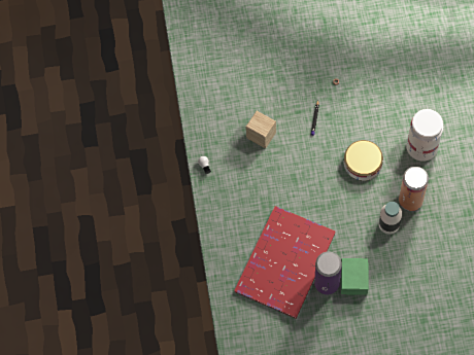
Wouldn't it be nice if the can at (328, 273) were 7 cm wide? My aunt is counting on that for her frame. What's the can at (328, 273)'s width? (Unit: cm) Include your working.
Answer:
Distance ≈ 271.9 cm
Opposite edges: (316, 272), (340, 274)
Apparent span = √((340 - 316)² + (274 - 272)²) = 24 px
Focal length ≈ 1350 px
Real span = distance × apparent span / focal length = 271.9 × 24 / 1350 = 4.8 cm
